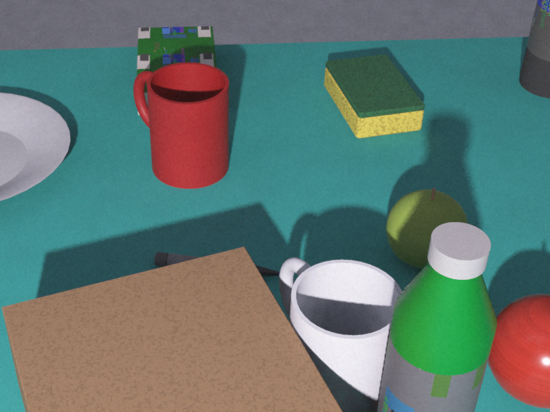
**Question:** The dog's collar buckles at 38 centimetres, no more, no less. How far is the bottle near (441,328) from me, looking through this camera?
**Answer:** 47 centimetres

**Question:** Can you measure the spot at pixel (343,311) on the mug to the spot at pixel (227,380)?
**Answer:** 12 centimetres

